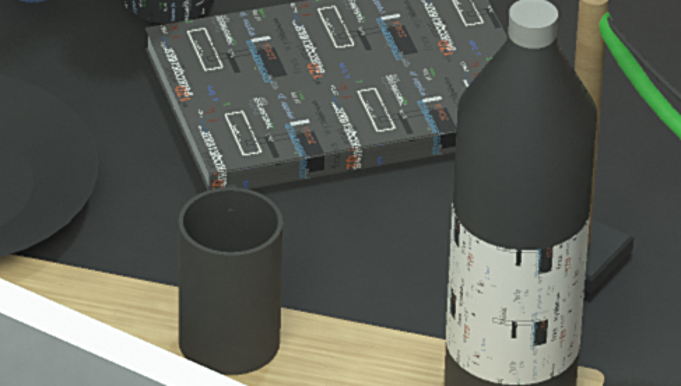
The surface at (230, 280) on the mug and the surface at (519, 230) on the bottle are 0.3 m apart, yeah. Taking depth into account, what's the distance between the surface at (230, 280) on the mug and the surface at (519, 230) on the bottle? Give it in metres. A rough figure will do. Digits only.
0.3
